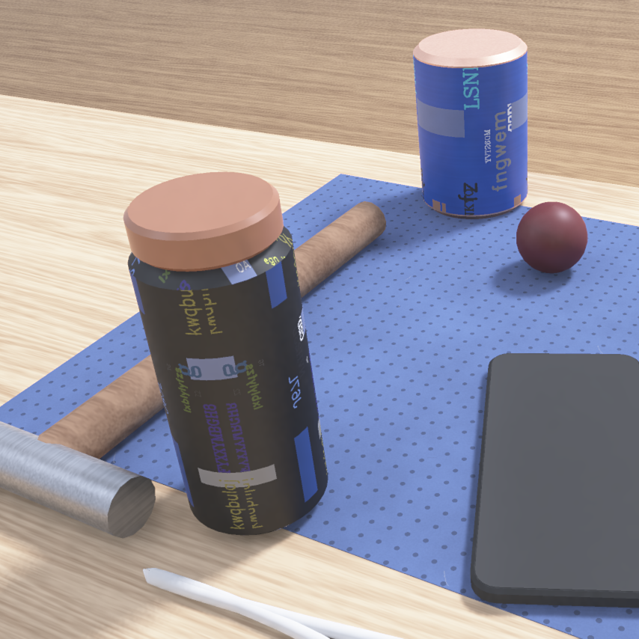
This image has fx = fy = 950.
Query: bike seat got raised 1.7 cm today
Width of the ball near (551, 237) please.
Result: Around 4.2 cm.
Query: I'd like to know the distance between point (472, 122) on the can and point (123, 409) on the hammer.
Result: Around 28.4 cm.
